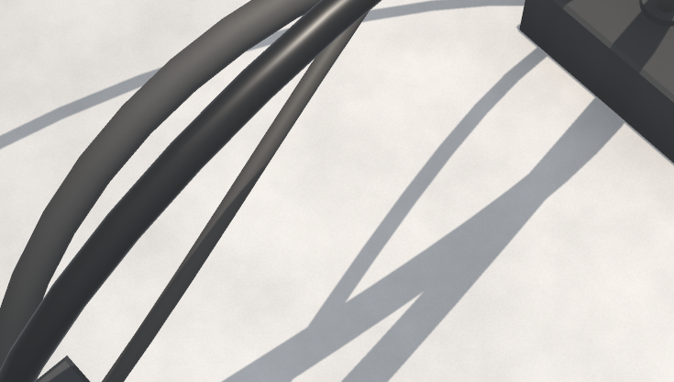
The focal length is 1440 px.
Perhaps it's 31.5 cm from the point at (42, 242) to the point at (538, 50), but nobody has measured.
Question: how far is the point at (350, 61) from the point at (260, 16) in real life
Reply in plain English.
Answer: The point at (260, 16) and the point at (350, 61) are 31.3 cm apart.

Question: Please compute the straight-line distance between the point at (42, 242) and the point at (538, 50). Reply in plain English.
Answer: Between the point at (42, 242) and the point at (538, 50), the distance is 36.6 cm.

